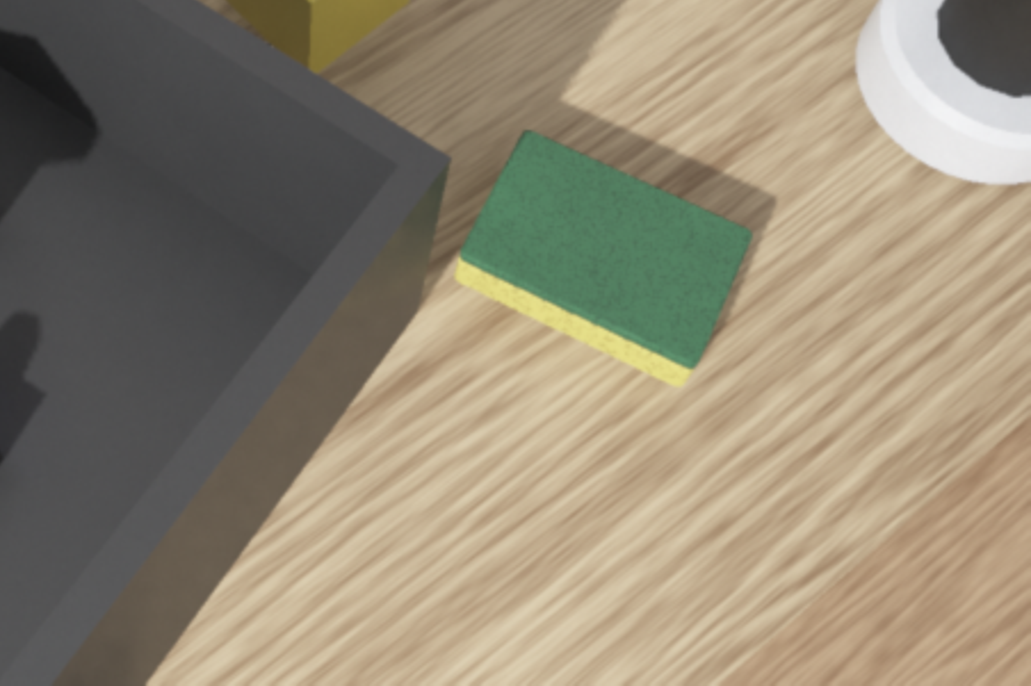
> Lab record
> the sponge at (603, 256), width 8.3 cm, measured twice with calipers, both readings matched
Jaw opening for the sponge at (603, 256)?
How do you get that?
Actual size ≈ 8.3 cm (from the question)
Answer: 8.3 cm
